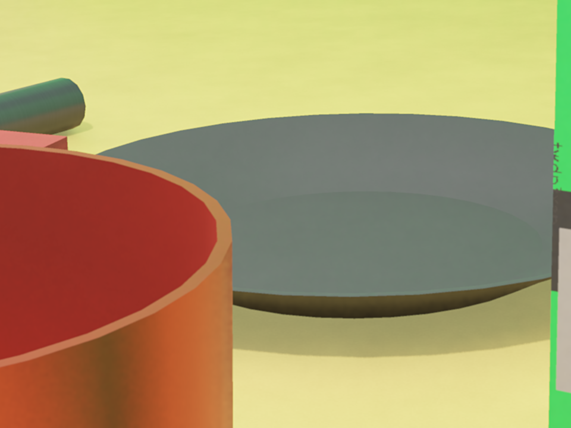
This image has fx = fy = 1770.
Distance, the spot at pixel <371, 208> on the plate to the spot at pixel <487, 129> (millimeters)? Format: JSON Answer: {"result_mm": 74}
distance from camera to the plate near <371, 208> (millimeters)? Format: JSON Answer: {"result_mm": 697}
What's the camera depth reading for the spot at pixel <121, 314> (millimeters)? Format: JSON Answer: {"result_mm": 432}
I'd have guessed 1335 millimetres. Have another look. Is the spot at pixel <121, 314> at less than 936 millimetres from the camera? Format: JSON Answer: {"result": true}
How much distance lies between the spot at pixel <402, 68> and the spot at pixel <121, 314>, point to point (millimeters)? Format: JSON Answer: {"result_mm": 550}
